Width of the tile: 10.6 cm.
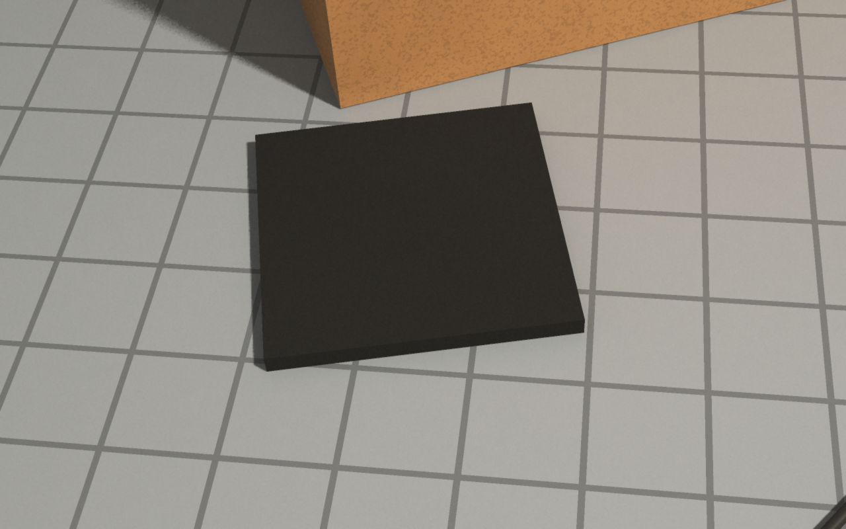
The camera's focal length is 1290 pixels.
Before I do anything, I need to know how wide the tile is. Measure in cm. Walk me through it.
Real size ≈ 10.6 cm, as given
There's nothing to calculate: the width is 10.6 cm.
